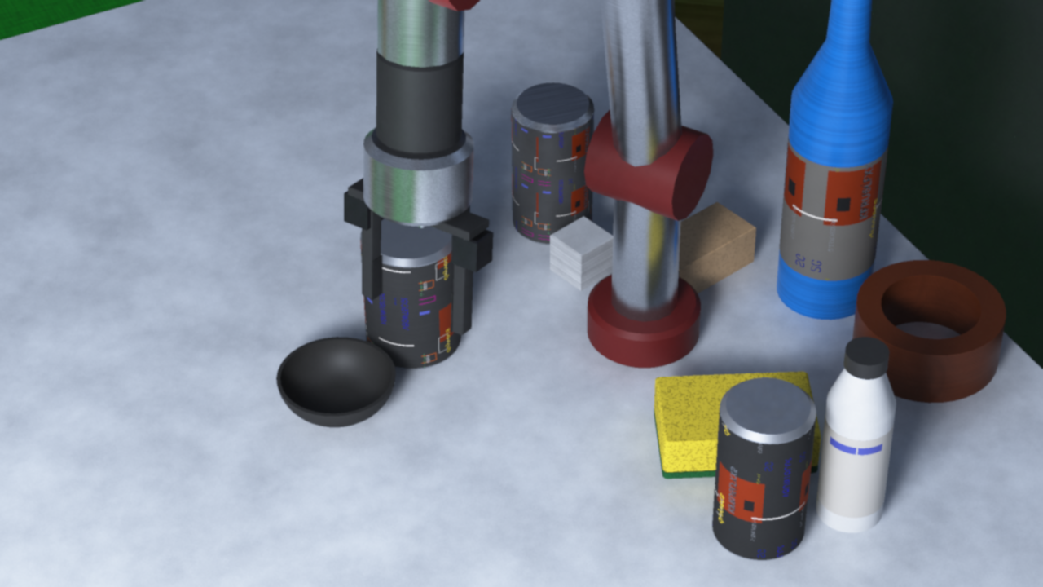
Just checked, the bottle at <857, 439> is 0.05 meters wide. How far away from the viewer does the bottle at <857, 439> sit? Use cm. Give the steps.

Physical size = 5.0 cm, as given
Edge pixels: (824, 430), (892, 438)
Size in pixels = √((892 − 824)² + (438 − 430)²) = 68 px
Focal length ≈ 2440 px
Distance = focal length × physical size ÷ size in pixels = 2440 × 5.0 ÷ 68 = 179.4 cm
